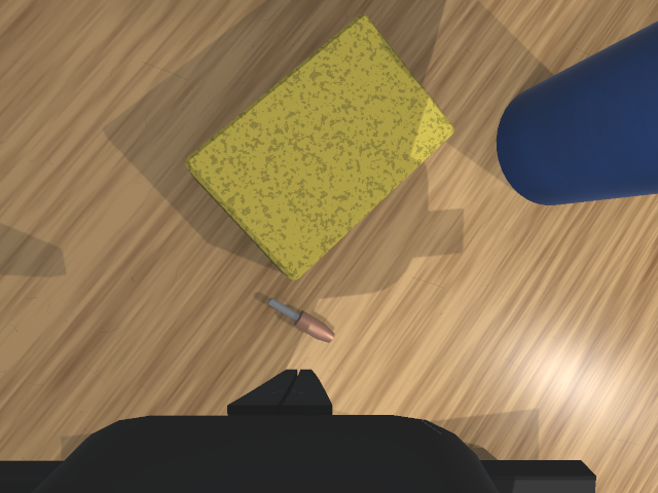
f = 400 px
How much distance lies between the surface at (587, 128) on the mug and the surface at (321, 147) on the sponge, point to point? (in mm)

119 mm

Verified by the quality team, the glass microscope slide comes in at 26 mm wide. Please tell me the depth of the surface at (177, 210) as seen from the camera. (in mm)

202 mm

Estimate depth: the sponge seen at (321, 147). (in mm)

185 mm

